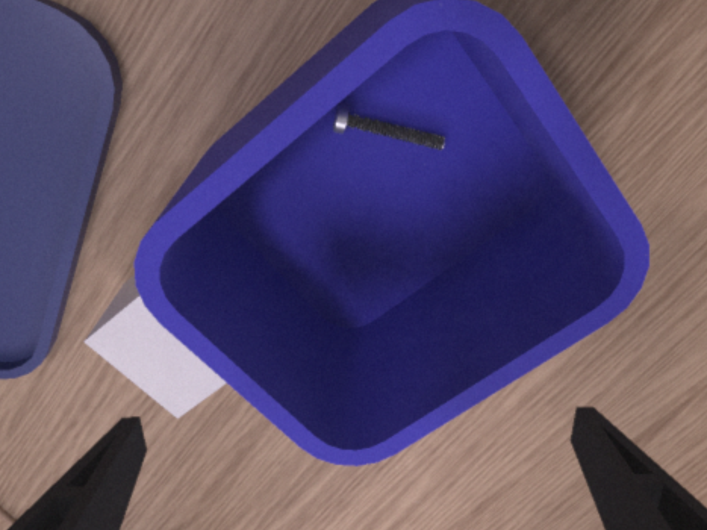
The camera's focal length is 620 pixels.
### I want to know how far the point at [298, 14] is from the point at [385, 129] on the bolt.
52 mm

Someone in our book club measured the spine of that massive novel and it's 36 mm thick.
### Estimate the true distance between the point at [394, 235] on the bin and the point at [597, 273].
92 mm

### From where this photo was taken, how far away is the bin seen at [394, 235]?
266 mm

